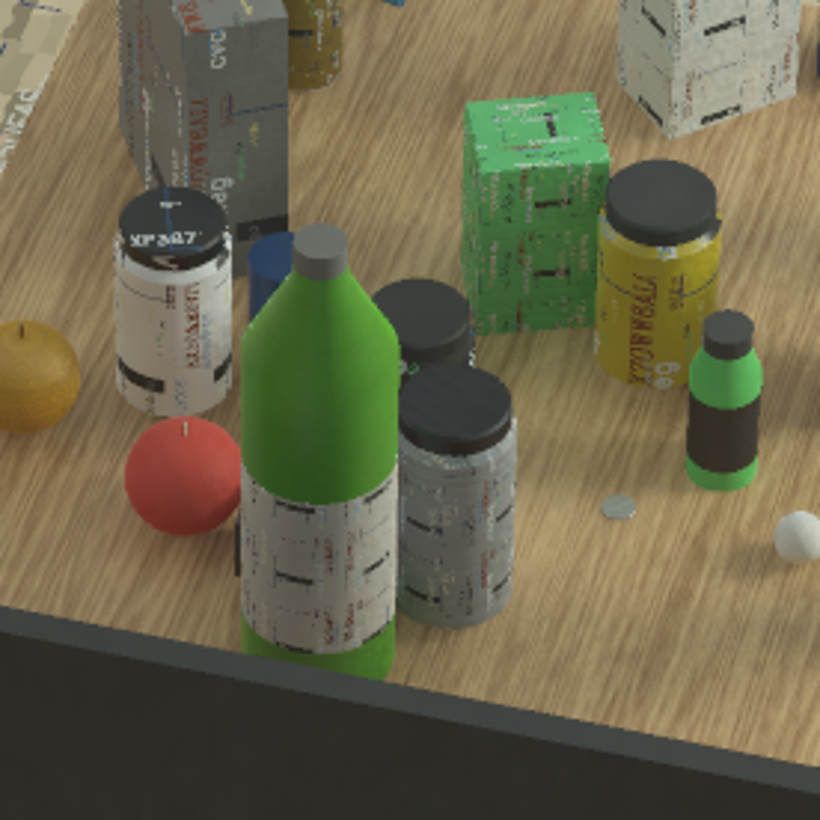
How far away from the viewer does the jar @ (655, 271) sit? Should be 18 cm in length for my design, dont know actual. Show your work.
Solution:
Physical size ~ 13.8 cm
Opposite edges: (654, 388), (662, 162)
Size in the image = sqrt((662 - 654)**2 + (388 - 162)**2) = 226 px
Focal length ~ 7900 px
Distance = focal length * physical size / size in the image = 7900 * 13.8 / 226 = 482.4 cm
